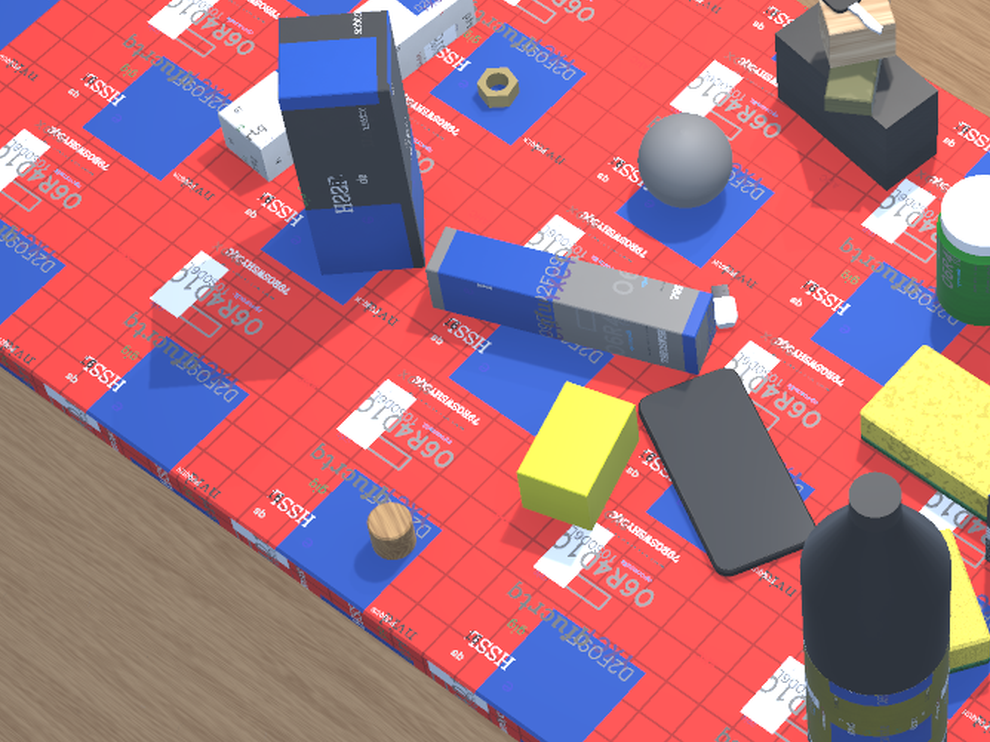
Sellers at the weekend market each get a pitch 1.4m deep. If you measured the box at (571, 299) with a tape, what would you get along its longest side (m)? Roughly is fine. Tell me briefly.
The longest visible dimension of the box at (571, 299) is 0.2m.

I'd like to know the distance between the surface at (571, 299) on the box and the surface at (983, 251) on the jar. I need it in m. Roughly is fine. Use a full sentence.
A straight line from the surface at (571, 299) on the box to the surface at (983, 251) on the jar would be 0.3m long.

